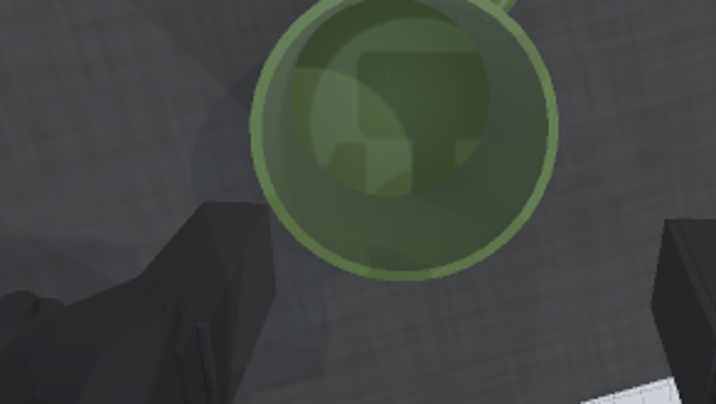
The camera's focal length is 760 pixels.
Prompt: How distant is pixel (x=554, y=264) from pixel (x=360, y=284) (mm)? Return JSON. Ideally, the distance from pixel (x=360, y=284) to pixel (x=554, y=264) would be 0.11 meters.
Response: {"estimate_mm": 85}

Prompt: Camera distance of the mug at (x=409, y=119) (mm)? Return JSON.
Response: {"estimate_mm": 312}

